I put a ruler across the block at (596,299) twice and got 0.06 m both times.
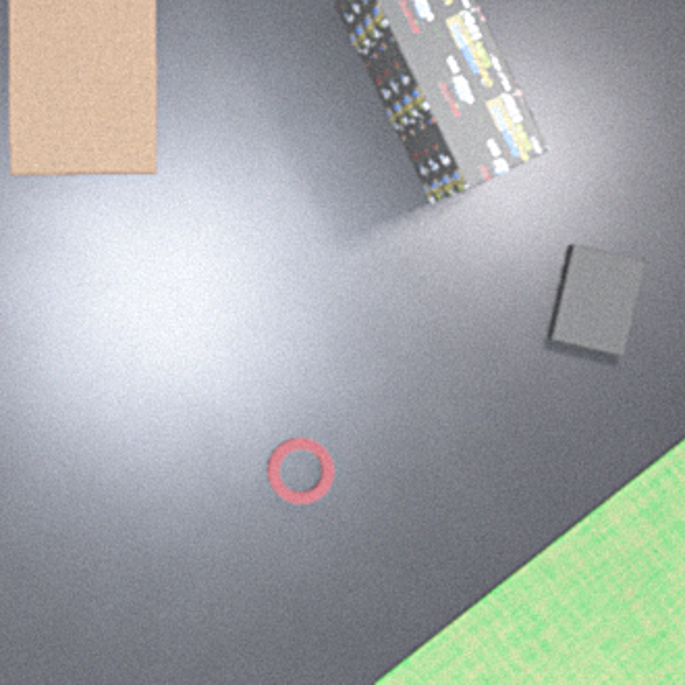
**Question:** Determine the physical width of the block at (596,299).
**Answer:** 0.06 m

